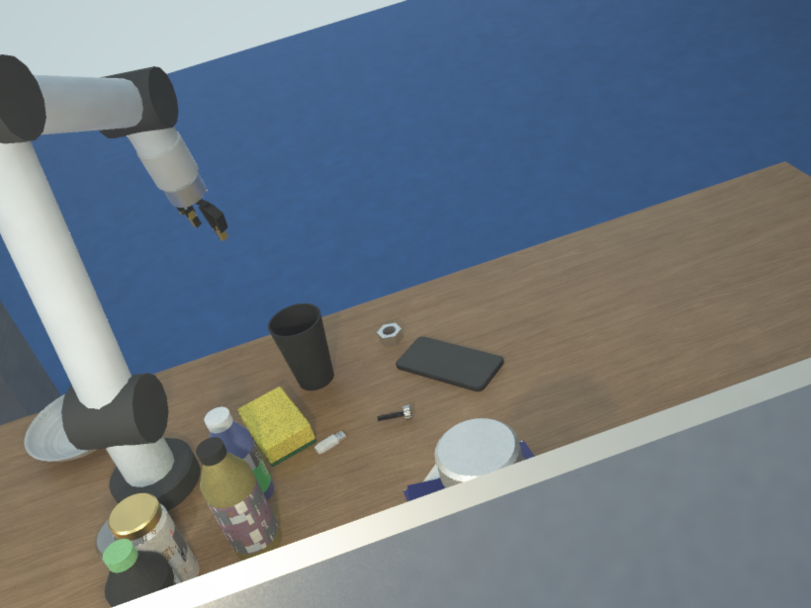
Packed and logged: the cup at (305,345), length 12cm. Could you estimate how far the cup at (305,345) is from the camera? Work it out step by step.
Physical size = 12.0 cm (your figure)
Endpoints: (287, 306), (326, 384)
Size in pixels = sqrt((326 - 287)**2 + (384 - 306)**2) = 87 px
Focal length ~ 810 px
Distance from the camera = focal length * physical size / size in pixels = 810 * 12.0 / 87 = 111.7 cm
